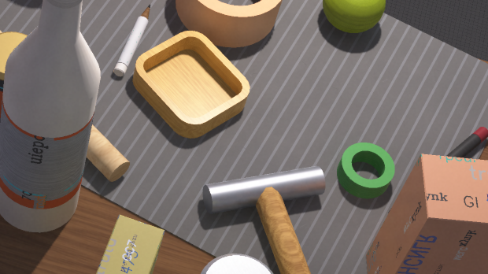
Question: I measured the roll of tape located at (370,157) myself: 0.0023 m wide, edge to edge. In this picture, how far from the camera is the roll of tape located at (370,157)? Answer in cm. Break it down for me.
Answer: 0.0023 m can't be right, so I'll go by the picture.
Real size ≈ 5.0 cm
Edges: (341, 158), (389, 182)
Apparent size = √((389 − 341)² + (182 − 158)²) = 54 px
Focal length ≈ 1390 px
Depth = focal length × real size / apparent size = 1390 × 5.0 / 54 = 128.7 cm
